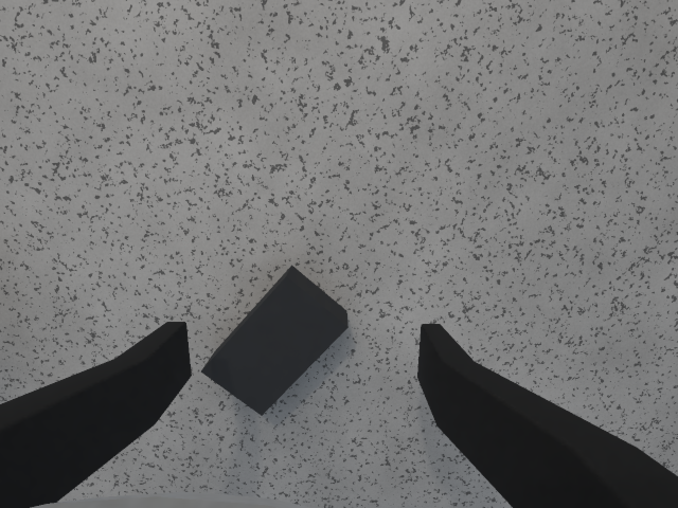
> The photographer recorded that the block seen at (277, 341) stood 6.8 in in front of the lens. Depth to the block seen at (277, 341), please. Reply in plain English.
The block seen at (277, 341) has a depth from the camera of 6.8 in.
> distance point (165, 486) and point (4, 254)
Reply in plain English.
Measured in 3D, the distance from point (165, 486) to point (4, 254) is 6.8 in.
